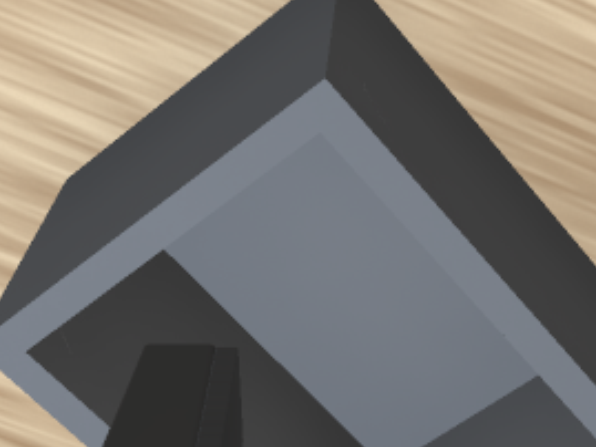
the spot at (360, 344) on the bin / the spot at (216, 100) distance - 79 millimetres
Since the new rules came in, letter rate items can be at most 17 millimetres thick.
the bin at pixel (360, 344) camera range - 264 millimetres
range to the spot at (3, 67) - 241 millimetres
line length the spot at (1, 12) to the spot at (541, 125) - 112 millimetres
